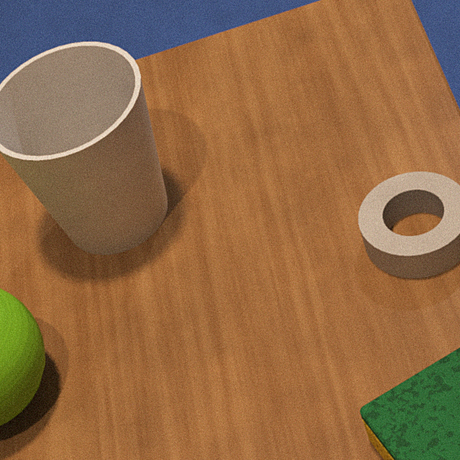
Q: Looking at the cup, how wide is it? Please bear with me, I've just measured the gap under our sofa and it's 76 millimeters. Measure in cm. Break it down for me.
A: Distance from the camera ≈ 69.0 cm
Edges: (11, 166), (153, 135)
Size in the image = √((153 - 11)² + (166 - 135)²) = 145 px
Focal length ≈ 1270 px
Physical size = distance from the camera × size in the image / focal length = 69.0 × 145 / 1270 = 7.9 cm
